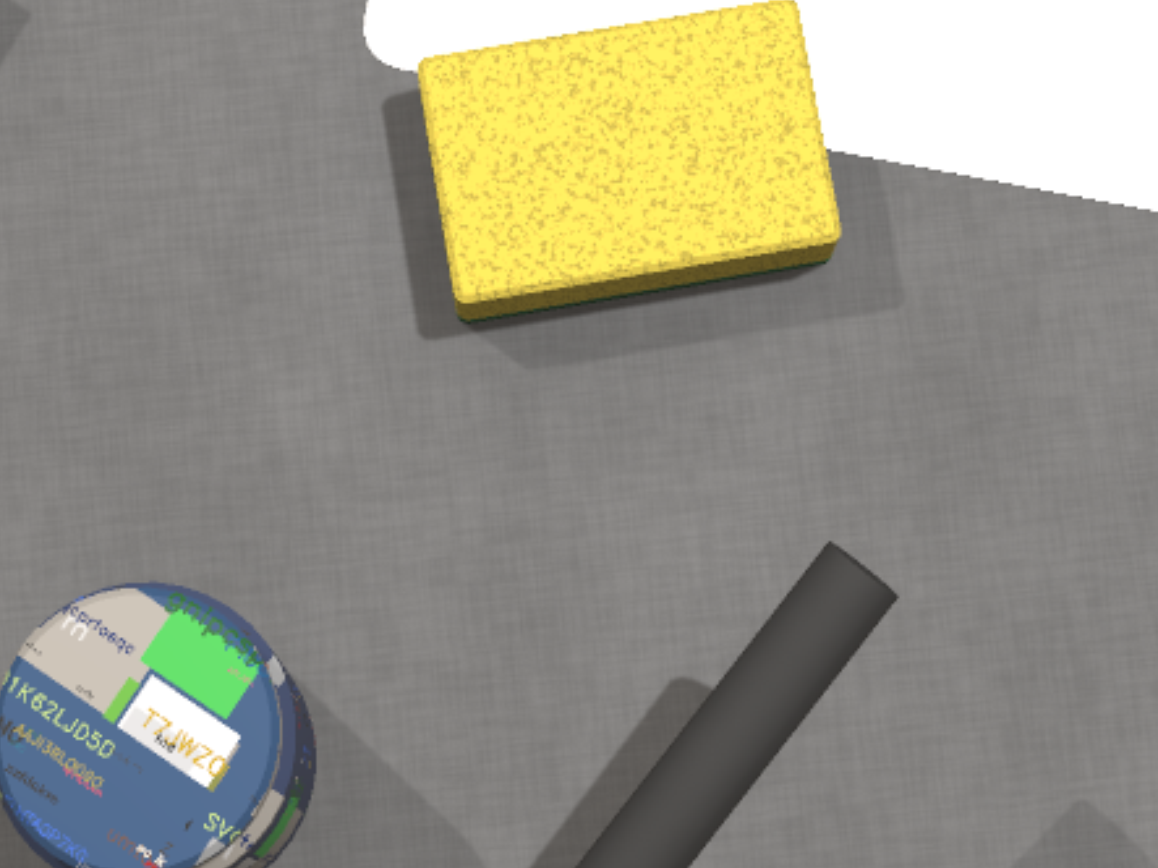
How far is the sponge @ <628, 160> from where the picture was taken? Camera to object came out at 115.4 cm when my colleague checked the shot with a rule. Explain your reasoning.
Depth ≈ 115.4 cm (your figure)
No estimate is needed, so the answer is 115.4 cm.
